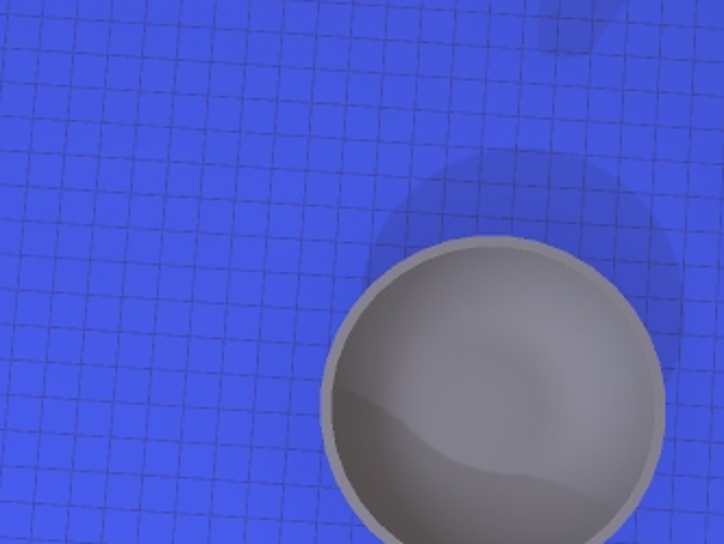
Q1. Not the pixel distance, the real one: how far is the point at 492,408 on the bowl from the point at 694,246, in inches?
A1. approx. 3.1 in

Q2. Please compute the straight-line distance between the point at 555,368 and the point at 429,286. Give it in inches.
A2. approx. 1.8 in

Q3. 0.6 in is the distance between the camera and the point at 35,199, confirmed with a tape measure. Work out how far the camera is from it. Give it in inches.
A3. About 11.3 in, going by the photo. Is 0.6 in a typo?

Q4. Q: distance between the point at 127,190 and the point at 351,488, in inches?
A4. approx. 4.6 in

